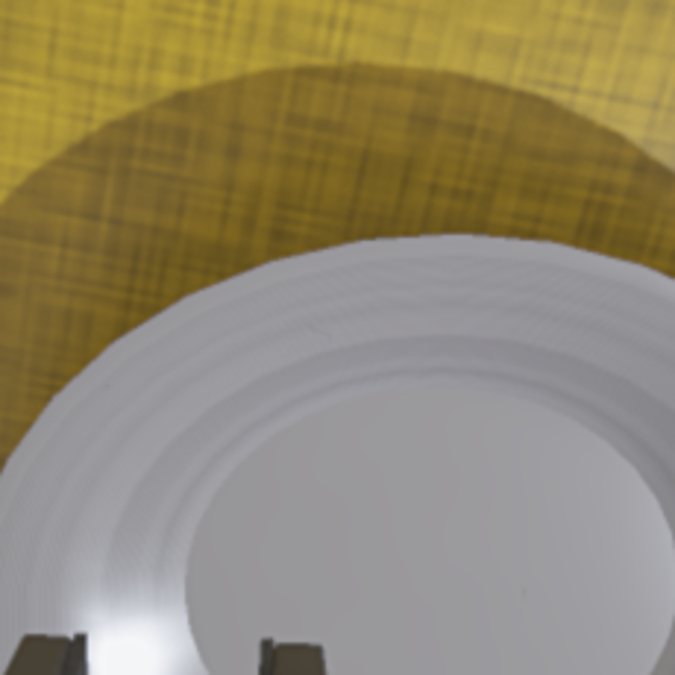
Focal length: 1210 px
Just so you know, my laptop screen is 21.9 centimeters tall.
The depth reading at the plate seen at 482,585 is 20.9 centimeters.
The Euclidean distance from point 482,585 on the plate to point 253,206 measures 7.6 centimeters.
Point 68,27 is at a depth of 16.7 centimeters.
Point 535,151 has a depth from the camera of 17.6 centimeters.
